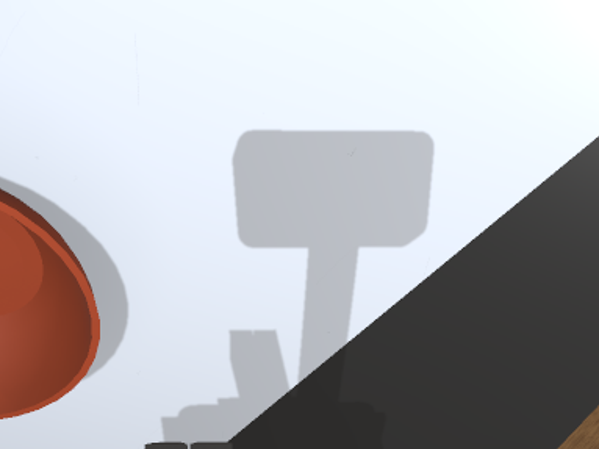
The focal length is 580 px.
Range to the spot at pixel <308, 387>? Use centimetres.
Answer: 30.3 cm
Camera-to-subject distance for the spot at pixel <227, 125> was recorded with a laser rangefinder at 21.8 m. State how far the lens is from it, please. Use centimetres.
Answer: 21.8 m can't be right. It looks like about 21.8 cm.
